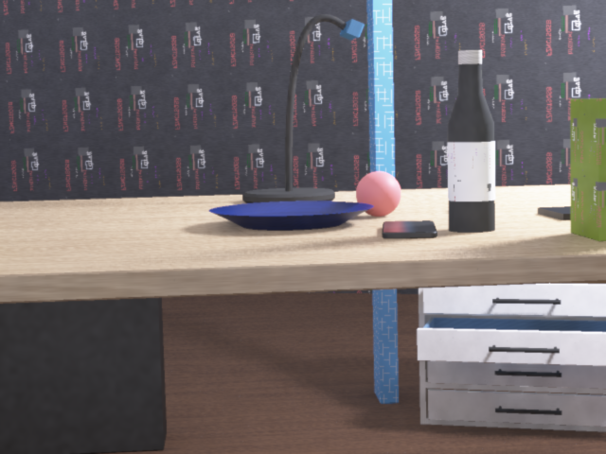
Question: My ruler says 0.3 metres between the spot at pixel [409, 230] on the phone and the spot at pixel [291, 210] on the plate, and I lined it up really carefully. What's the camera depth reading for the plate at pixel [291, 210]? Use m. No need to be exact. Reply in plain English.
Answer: The camera sees the plate at pixel [291, 210] at a depth of 1.7 metres.

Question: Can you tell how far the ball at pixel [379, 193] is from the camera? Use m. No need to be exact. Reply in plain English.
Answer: The distance between the lens and the ball at pixel [379, 193] is 1.7 metres.

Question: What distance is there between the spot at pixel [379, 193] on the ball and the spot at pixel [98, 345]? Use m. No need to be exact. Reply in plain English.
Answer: The distance from the spot at pixel [379, 193] on the ball to the spot at pixel [98, 345] is 1.2 metres.

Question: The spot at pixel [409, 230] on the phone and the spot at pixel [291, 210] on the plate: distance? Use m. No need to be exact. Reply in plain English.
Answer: The vector from the spot at pixel [409, 230] on the phone to the spot at pixel [291, 210] on the plate has a length of 0.3 metres.

